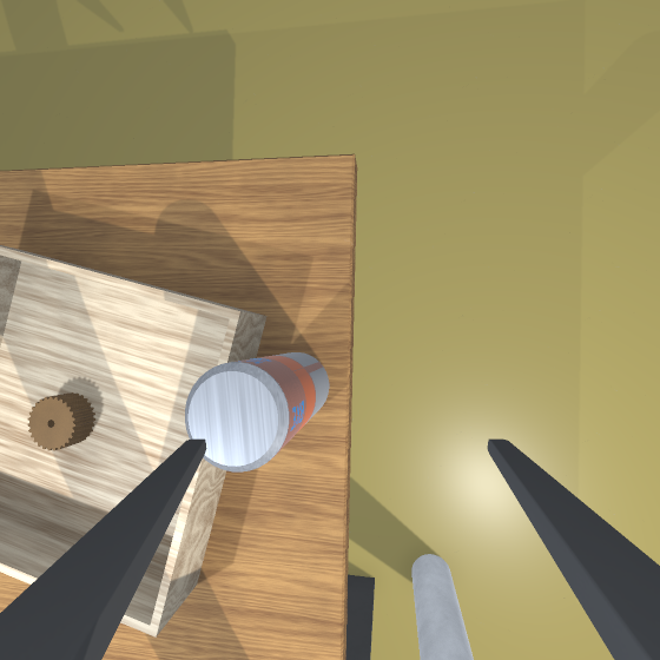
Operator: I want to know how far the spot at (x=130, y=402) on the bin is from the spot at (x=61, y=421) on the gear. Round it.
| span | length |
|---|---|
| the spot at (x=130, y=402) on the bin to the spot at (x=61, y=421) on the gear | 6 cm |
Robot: 6 cm
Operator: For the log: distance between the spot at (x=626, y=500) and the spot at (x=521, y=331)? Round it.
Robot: 49 cm
